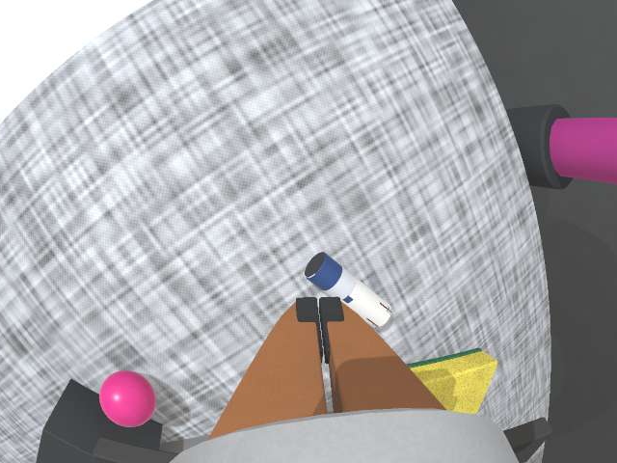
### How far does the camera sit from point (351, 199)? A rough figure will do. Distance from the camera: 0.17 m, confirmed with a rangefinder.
0.17 m.

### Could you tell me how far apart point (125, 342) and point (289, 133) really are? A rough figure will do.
0.15 m.

